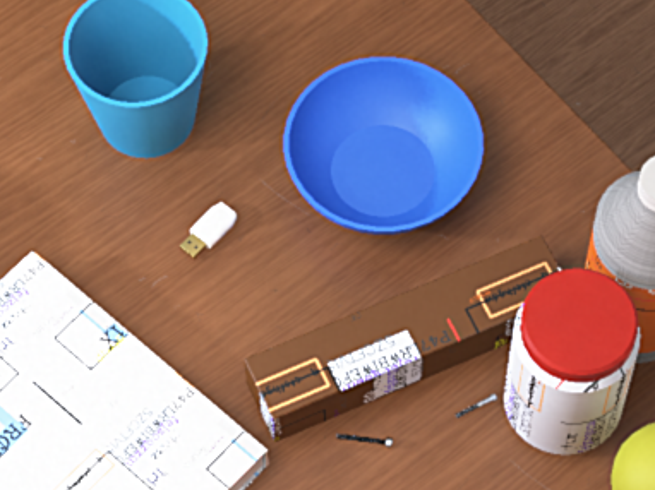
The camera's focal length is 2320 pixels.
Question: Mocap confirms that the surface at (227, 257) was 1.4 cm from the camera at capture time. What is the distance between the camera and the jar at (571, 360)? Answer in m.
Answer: Roughly 1.27 m from the viewpoint.

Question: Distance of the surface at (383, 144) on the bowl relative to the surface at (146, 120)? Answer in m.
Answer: About 0.16 m, straight-line.

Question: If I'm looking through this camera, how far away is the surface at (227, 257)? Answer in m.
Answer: It looks closer to 1.44 m, so I'd double-check that 1.4 cm.

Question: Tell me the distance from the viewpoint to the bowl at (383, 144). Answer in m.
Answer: The camera is 1.47 m from the bowl at (383, 144).

